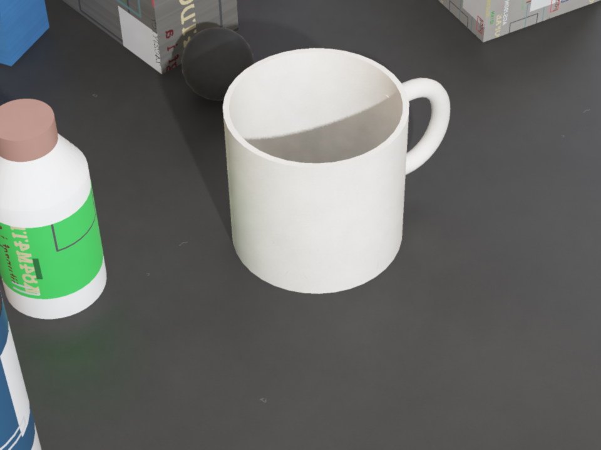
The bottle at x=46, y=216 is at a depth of 62.4 centimetres.
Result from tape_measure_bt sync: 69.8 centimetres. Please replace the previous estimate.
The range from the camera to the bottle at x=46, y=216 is 69.8 centimetres.
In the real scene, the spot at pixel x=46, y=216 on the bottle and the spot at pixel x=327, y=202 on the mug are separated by 14.9 centimetres, point to point.
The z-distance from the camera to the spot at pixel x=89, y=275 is 74.6 centimetres.
